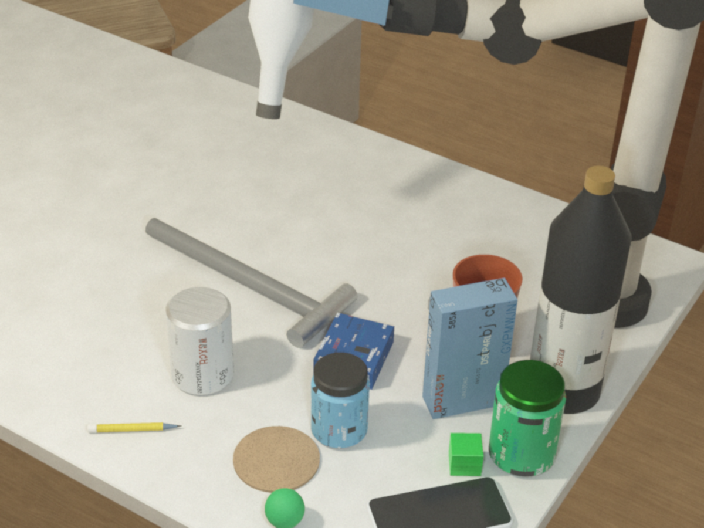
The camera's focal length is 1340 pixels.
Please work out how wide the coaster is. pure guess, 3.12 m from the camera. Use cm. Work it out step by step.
Distance from the camera ≈ 148.1 cm
Edge pixels: (233, 459), (319, 459)
Size in pixels = 319 - 233 = 86 px
Real size = distance from the camera · size in pixels / focal length = 148.1 · 86 / 1340 = 9.5 cm
